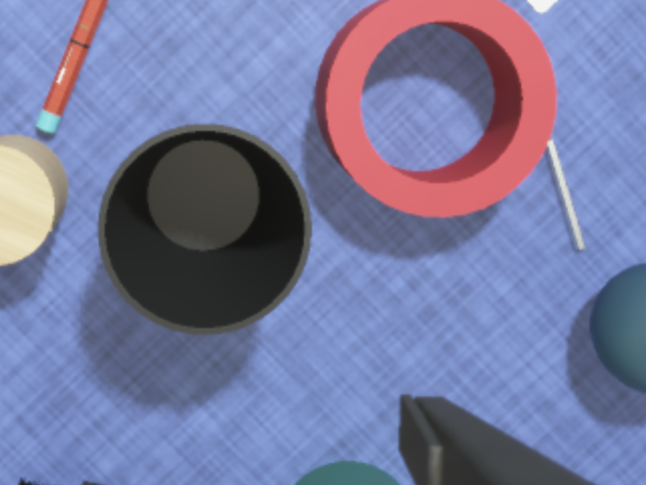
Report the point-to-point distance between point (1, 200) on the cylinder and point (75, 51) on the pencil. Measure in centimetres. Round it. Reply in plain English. ~9 cm
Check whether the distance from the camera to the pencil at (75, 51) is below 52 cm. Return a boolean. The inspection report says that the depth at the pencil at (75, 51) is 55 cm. False.
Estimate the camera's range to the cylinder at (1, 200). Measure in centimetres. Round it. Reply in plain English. The camera is 51 cm from the cylinder at (1, 200).
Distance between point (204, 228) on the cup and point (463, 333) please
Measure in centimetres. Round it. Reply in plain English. Straight line: 16 cm.
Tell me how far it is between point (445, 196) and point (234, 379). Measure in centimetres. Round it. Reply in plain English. 16 cm
